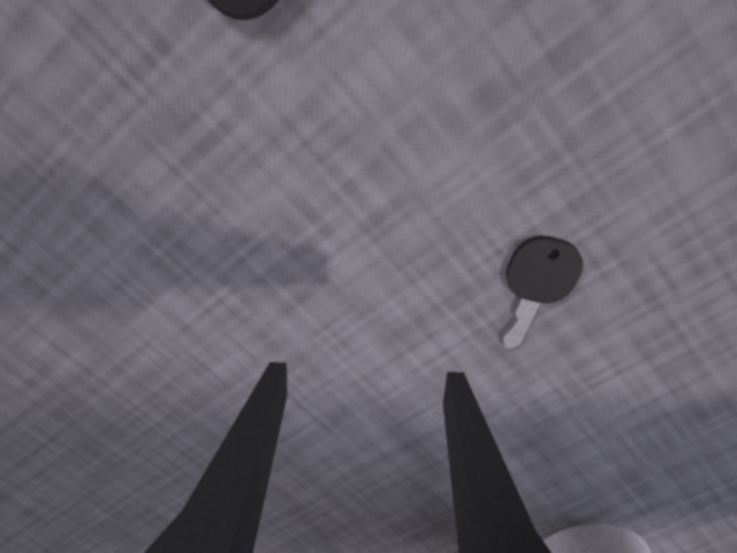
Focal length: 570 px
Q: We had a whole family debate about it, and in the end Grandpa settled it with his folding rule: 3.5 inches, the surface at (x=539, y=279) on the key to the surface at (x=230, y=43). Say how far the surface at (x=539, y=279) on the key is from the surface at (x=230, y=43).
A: 3.5 inches.
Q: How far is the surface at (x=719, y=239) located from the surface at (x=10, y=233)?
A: 6.8 inches.
